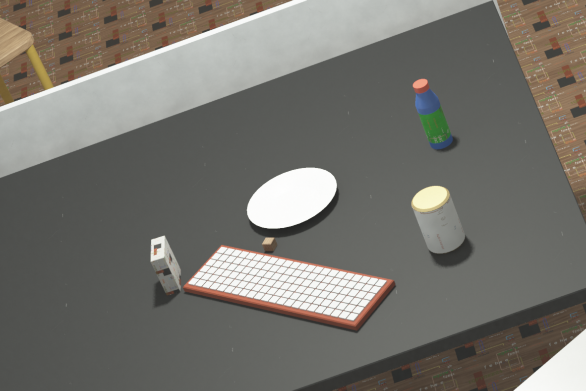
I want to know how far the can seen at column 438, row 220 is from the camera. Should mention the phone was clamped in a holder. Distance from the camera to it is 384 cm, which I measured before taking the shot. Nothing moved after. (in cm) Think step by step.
Distance = 384.0 cm (from the question)
So the depth is 384.0 cm.
